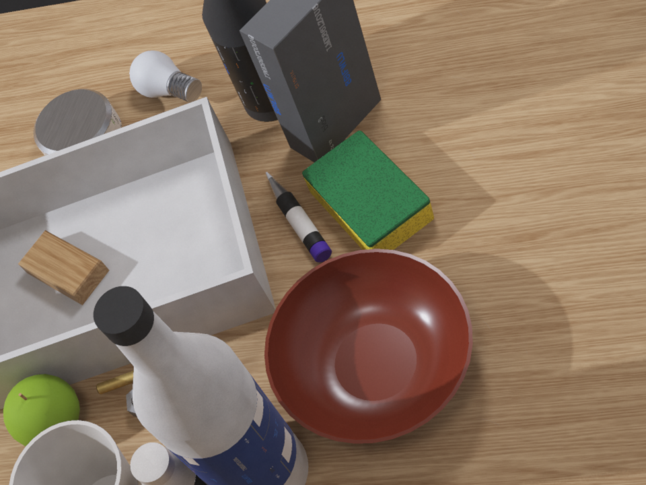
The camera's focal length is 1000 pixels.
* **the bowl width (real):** 6.7 inches
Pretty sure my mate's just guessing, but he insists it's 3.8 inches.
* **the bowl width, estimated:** 6.7 inches
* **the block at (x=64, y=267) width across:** 1.7 inches
